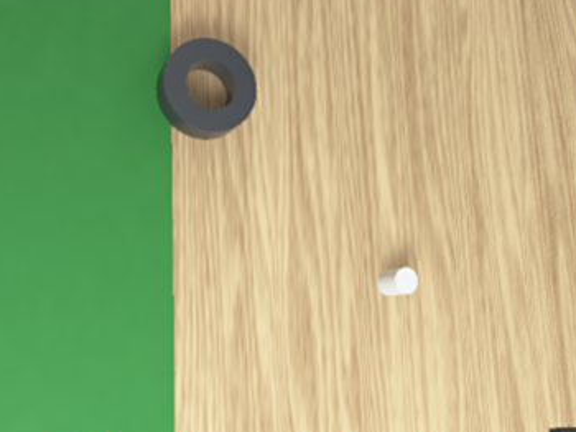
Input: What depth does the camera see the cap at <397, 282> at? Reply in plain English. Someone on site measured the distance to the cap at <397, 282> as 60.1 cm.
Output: The camera is separated from the cap at <397, 282> by 60.1 cm.
